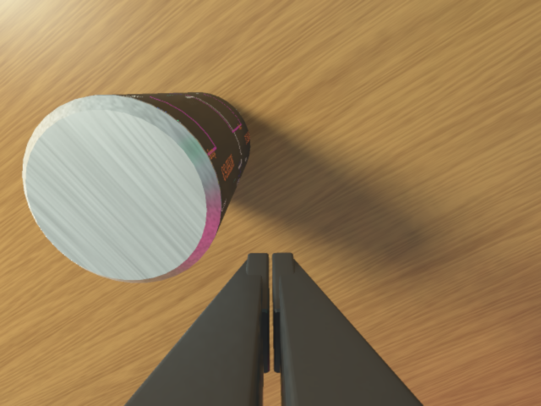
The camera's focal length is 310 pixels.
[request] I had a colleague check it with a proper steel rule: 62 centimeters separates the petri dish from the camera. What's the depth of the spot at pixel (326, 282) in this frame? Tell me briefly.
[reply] Estimated at 25 centimeters.
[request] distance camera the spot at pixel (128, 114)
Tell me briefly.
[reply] Estimated at 8.9 centimeters.
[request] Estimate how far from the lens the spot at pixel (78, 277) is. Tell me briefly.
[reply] Maybe 25.5 centimeters.
